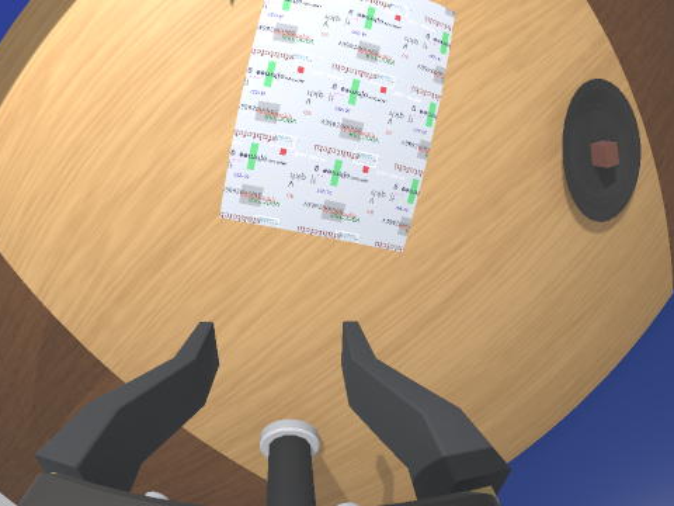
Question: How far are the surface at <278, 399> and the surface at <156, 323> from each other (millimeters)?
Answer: 194 mm.

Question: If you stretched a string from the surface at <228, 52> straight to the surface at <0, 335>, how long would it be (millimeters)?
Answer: 2040 mm.

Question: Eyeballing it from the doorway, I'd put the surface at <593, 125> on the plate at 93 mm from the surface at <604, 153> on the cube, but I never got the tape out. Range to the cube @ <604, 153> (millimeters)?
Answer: 361 mm.

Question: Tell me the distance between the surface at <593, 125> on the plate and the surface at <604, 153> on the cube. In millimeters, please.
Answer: 48 mm.

